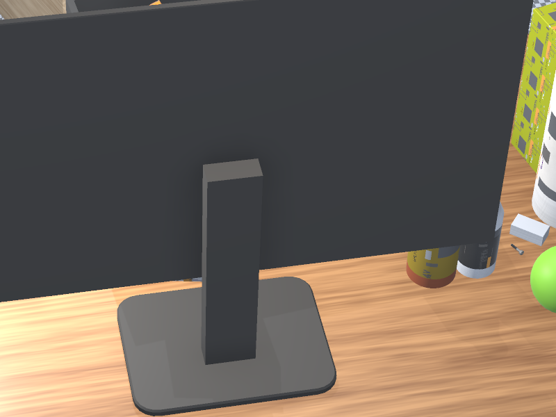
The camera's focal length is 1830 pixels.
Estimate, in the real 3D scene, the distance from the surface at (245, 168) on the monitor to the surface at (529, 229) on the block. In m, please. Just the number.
0.47

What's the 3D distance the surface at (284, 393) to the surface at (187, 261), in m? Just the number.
0.18

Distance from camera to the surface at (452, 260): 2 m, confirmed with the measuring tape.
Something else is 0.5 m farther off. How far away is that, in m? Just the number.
2.5

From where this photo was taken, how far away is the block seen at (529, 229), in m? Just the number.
2.07

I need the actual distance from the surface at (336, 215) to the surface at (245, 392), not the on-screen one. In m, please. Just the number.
0.21

